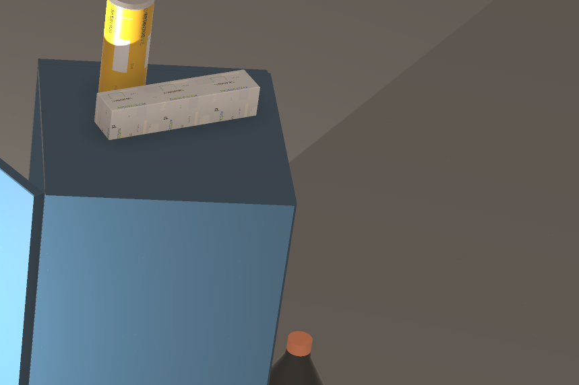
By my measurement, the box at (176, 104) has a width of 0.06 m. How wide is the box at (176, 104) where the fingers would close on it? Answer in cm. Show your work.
Physical size ≈ 6.0 cm (from the question)
There's nothing to calculate: the width is 6.0 cm.
